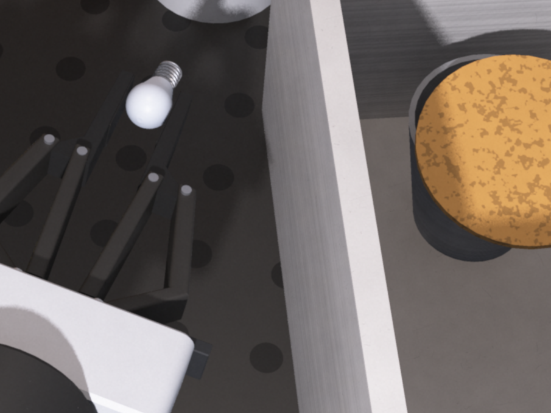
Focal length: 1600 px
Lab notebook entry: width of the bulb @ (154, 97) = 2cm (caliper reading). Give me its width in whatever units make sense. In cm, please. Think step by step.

True size = 2.0 cm, as given
So the width is 2.0 cm.
